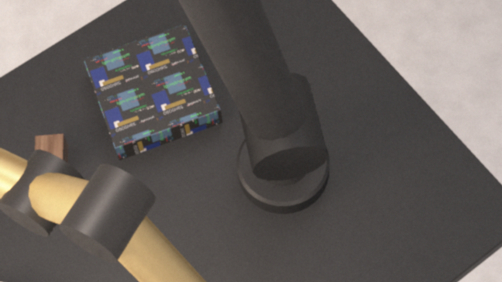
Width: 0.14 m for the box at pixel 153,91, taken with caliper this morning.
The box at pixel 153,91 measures 0.14 m across.
